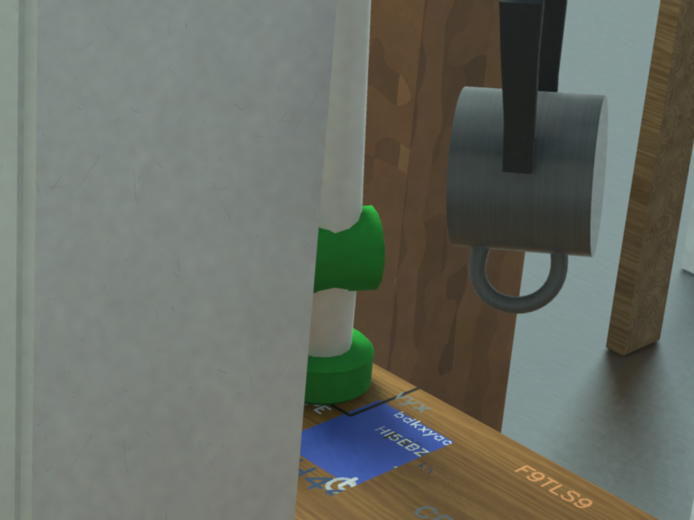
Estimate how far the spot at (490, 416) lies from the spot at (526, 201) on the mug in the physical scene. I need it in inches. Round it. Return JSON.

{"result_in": 76}

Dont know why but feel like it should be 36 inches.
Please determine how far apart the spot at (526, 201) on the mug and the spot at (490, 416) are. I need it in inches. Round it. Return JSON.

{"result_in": 76}

